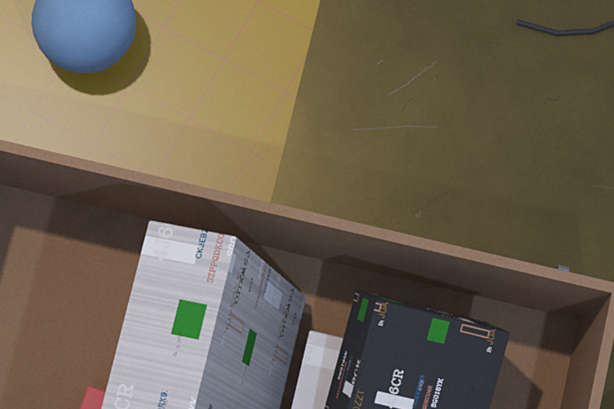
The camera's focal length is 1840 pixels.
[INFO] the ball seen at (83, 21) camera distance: 114 centimetres
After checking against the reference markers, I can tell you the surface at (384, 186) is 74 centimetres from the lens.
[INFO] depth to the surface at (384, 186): 74 centimetres
